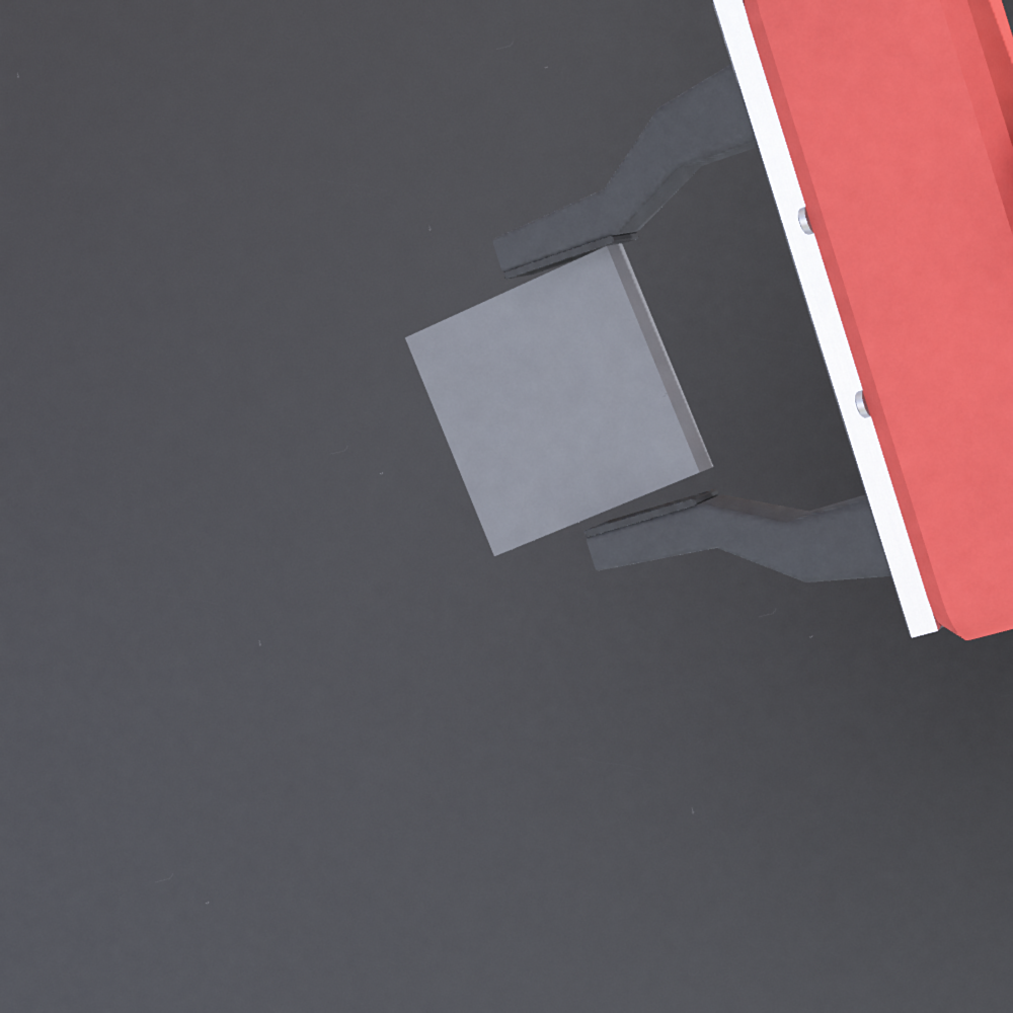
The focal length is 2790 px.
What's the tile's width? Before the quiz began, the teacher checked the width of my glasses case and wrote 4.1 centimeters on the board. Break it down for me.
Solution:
Depth ≈ 53.0 cm
Edges: (448, 443), (666, 353)
Size in pixels = √((666 - 448)² + (443 - 353)²) = 236 px
Physical size = depth · size in pixels / focal length = 53.0 · 236 / 2790 = 4.5 cm
